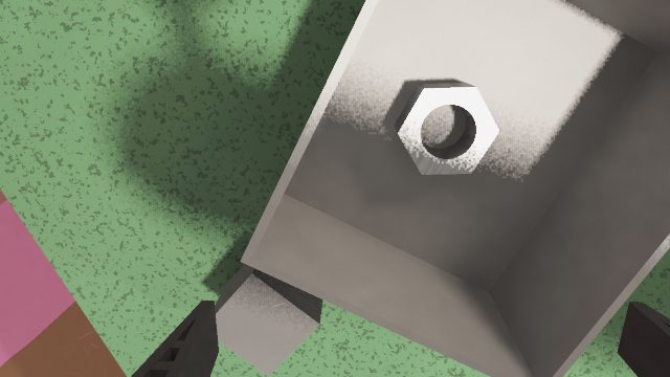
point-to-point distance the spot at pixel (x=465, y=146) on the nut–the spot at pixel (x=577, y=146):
59 mm
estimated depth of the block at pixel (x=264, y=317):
214 mm
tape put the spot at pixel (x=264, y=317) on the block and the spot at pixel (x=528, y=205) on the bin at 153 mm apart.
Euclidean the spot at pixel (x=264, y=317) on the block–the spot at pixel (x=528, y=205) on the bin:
153 mm
